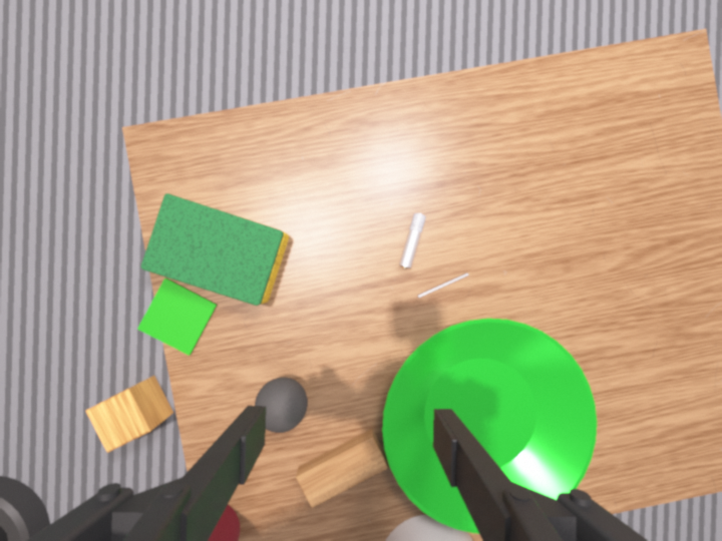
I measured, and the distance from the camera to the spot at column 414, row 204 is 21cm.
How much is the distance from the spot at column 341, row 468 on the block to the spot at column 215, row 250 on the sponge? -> About 14.4cm.
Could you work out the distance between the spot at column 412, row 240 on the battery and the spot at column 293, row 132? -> About 9.9cm.
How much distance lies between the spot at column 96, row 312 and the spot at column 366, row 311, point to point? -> About 16.4cm.
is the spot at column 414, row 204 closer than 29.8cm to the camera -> Yes.
